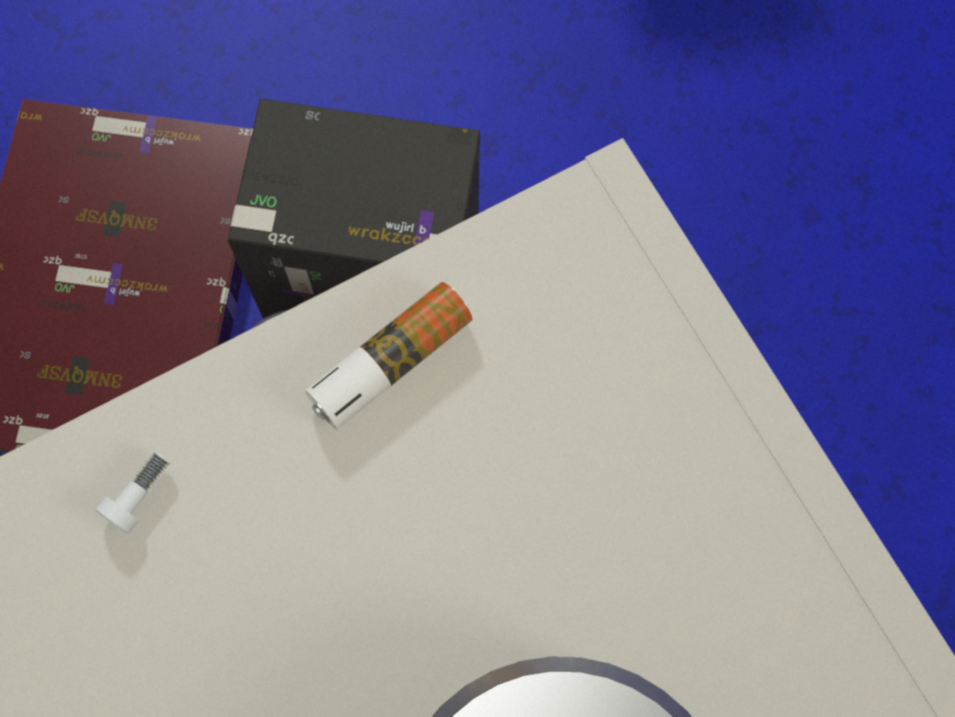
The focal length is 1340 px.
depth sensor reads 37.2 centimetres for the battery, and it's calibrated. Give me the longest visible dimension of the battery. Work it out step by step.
Distance ≈ 37.2 cm (given)
Edges: (316, 413), (460, 298)
Size in pixels = √((460 − 316)² + (413 − 298)²) = 184 px
Real size = distance × size in pixels / focal length = 37.2 × 184 / 1340 = 5.1 cm
